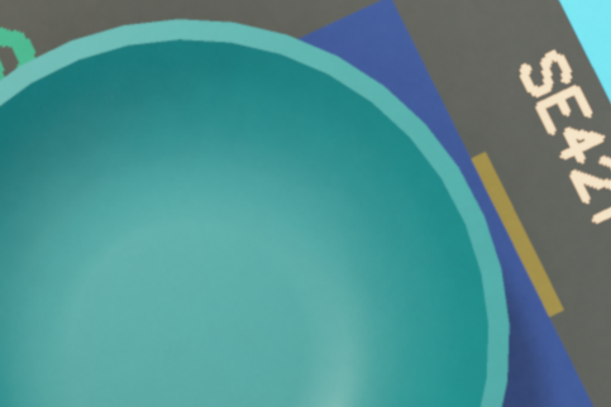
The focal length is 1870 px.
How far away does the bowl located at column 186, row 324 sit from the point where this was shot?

Its depth is about 29.2 cm.

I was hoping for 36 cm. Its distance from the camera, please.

About 29.2 cm.

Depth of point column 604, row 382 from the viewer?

I'd estimate 30 cm.

